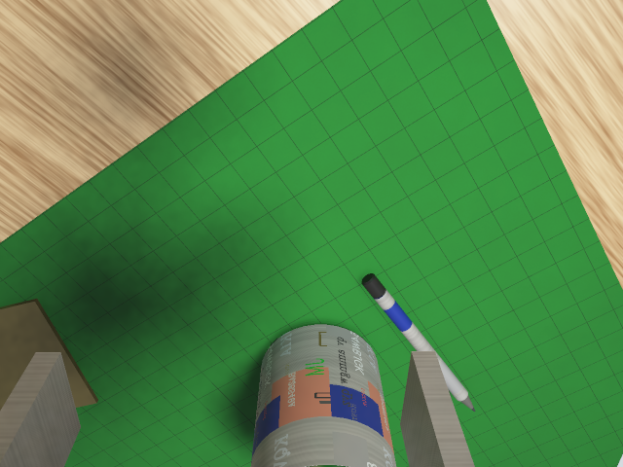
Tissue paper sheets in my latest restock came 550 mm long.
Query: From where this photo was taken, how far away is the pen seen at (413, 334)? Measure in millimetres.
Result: Approx. 321 mm
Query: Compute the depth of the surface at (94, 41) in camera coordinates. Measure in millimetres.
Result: Approx. 252 mm
